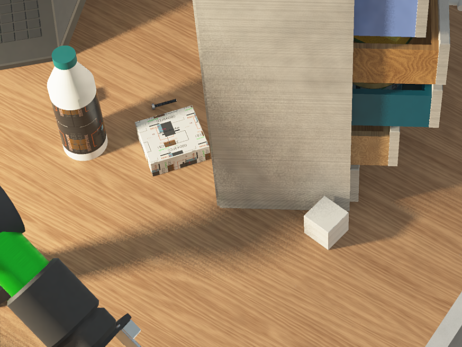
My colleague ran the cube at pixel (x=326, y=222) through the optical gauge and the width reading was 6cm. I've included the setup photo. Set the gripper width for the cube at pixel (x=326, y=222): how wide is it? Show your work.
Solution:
Actual span ≈ 6.0 cm (your figure)
Answer: 6.0 cm
